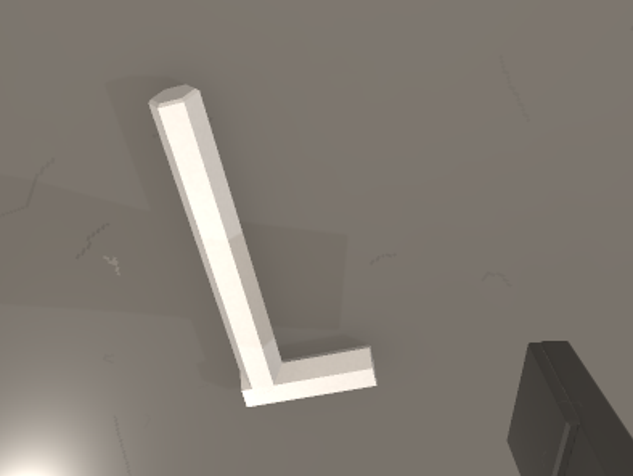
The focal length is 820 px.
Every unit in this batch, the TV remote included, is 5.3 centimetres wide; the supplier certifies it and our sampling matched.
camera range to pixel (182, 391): 16.9 centimetres.
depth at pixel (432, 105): 13.9 centimetres.
